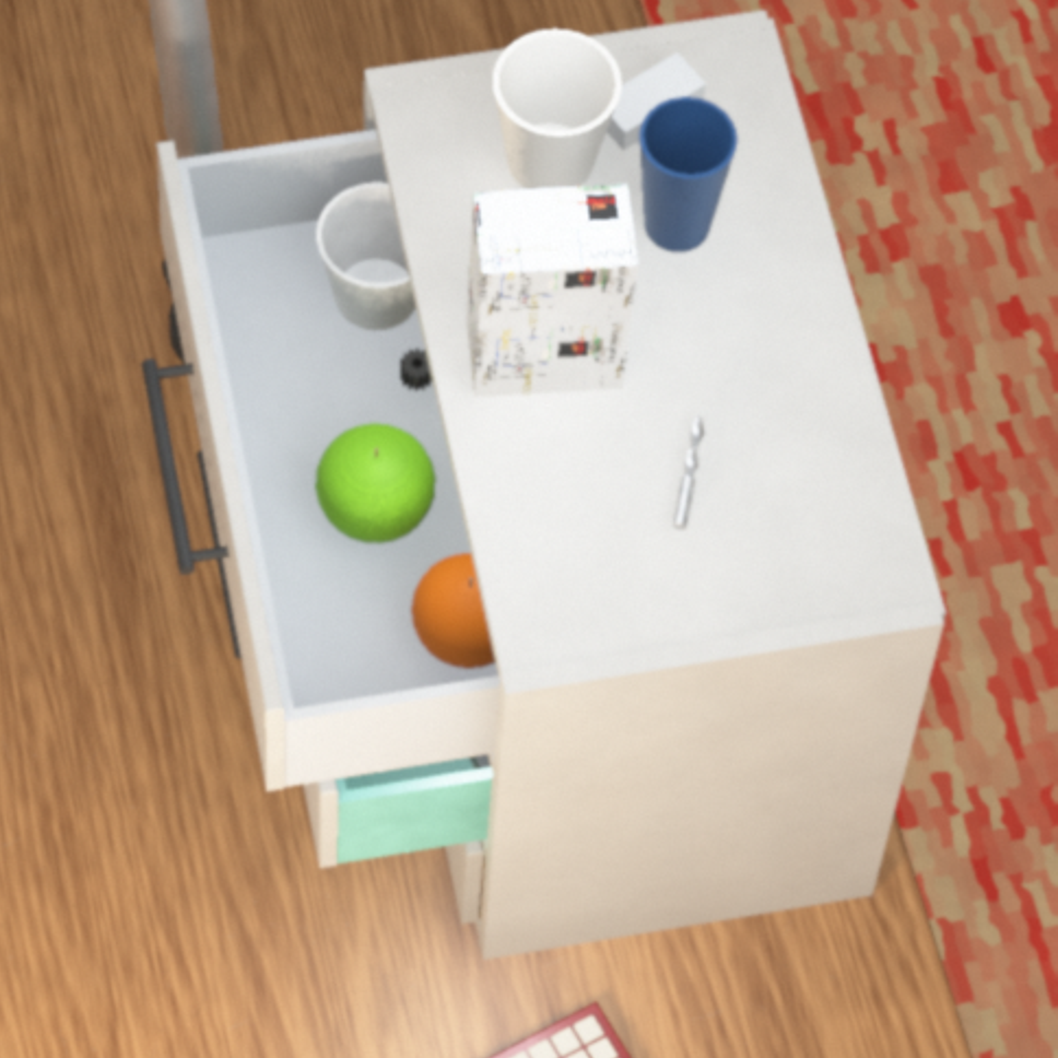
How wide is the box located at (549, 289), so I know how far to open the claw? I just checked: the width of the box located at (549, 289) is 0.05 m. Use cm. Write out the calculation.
Real size ≈ 5.0 cm (your figure)
No estimate is needed, so the answer is 5.0 cm.
